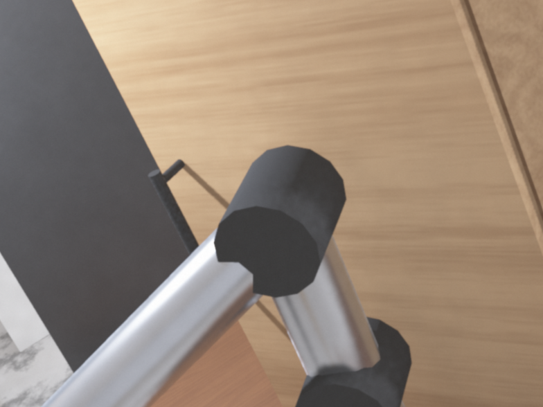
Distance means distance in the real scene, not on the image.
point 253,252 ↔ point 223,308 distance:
0.046 metres
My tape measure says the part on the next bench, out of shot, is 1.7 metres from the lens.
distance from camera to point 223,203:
0.984 metres
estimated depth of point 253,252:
0.773 metres
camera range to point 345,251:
0.932 metres
